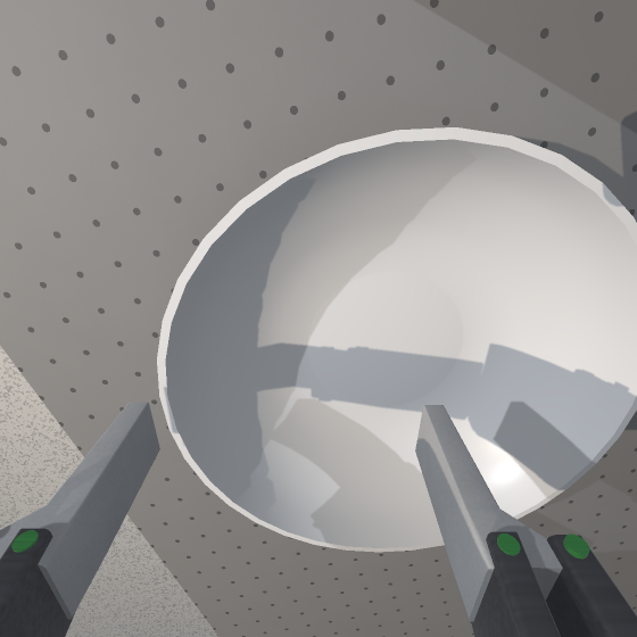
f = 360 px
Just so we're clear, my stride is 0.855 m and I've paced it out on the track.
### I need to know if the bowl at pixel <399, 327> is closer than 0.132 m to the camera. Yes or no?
no

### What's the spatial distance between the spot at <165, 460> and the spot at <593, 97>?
about 0.267 m

